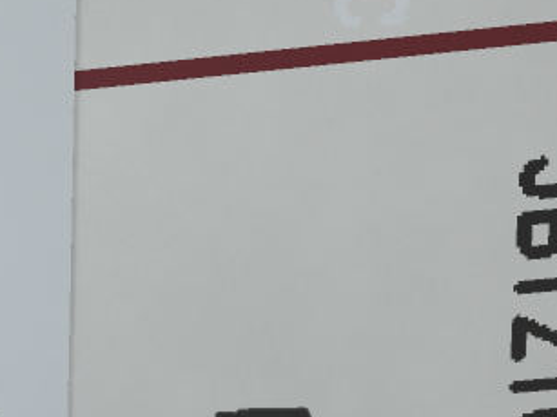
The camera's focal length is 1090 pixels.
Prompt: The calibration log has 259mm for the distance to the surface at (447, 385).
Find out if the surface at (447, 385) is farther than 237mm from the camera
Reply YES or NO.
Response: YES

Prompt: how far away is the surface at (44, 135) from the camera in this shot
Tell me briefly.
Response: 217mm from the camera.

